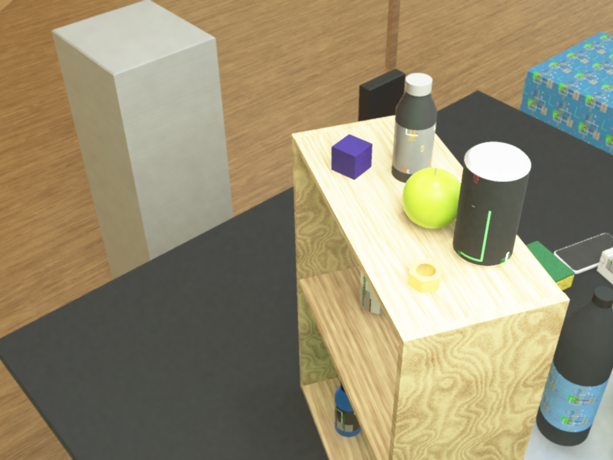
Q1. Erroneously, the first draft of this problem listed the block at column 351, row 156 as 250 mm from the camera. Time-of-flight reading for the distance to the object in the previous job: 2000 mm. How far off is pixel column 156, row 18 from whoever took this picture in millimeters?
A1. About 2153 mm

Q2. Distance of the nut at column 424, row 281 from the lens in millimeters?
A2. About 786 mm

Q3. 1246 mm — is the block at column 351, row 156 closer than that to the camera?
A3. Yes

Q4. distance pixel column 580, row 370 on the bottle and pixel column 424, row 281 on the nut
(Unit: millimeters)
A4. About 490 mm

